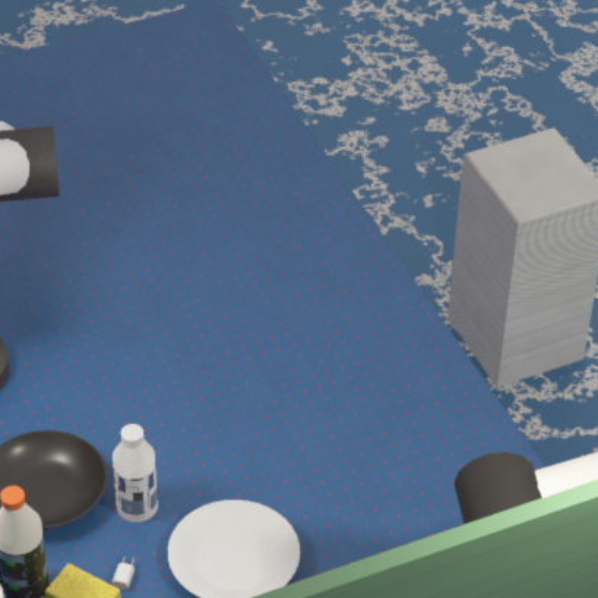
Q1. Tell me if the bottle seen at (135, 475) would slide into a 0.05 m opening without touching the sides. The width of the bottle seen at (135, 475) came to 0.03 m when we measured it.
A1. yes

